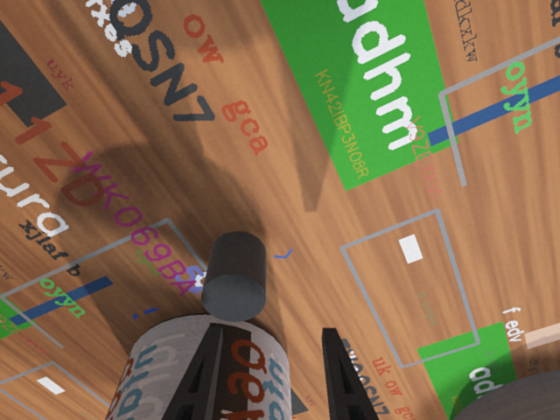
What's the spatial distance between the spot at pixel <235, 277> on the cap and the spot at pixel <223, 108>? 5.4 centimeters
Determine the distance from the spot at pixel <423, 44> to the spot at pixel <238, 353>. 12.3 centimeters
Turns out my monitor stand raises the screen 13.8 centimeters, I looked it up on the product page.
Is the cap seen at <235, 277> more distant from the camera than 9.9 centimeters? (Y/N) Y
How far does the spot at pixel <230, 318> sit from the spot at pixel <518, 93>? 11.8 centimeters
